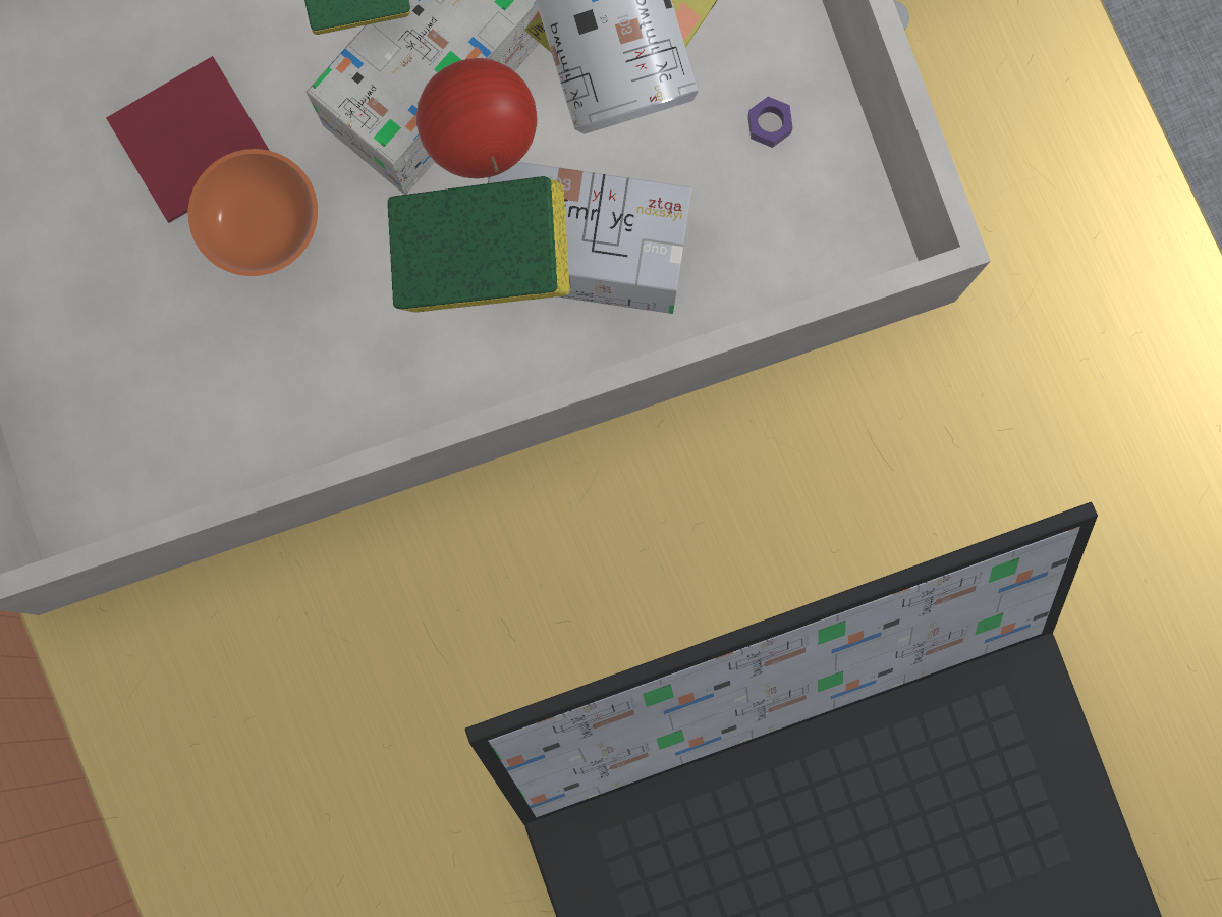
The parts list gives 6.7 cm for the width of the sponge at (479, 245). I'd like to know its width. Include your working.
Real size ~ 6.7 cm (from the question)
So the width is 6.7 cm.
